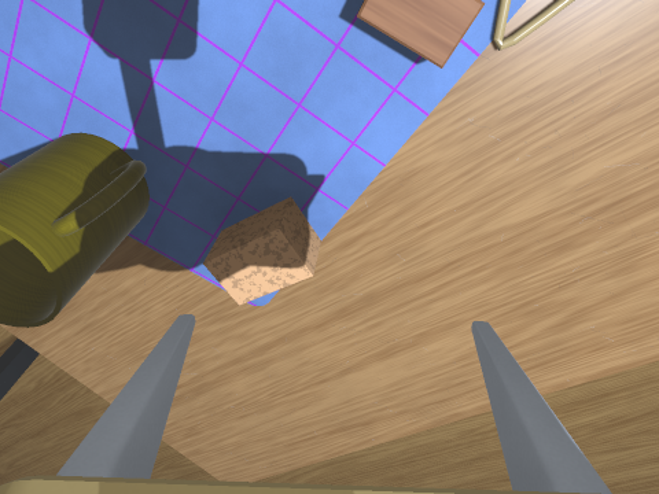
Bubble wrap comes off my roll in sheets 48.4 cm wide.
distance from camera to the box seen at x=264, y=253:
29.2 cm
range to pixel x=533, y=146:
27.9 cm
